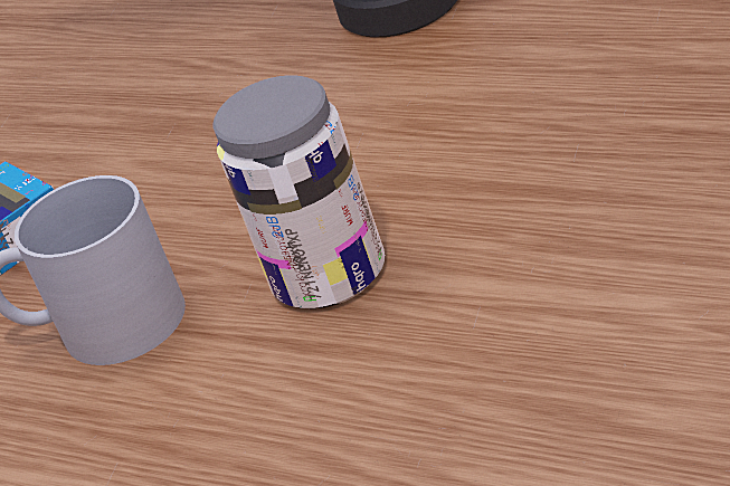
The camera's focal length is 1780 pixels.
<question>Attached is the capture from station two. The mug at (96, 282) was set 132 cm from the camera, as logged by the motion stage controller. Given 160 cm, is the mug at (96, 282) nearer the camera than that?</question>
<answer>yes</answer>
